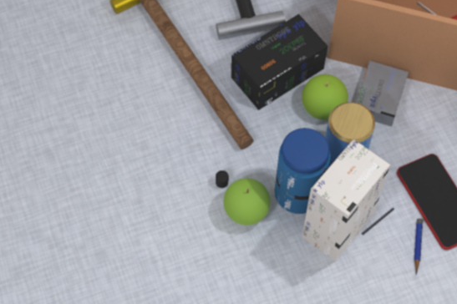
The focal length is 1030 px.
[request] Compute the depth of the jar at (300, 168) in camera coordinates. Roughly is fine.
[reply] 1.4 meters
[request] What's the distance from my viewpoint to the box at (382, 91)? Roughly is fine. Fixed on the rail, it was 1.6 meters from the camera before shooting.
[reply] 1.6 meters
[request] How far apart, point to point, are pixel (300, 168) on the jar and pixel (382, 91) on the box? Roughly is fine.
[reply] 0.3 meters
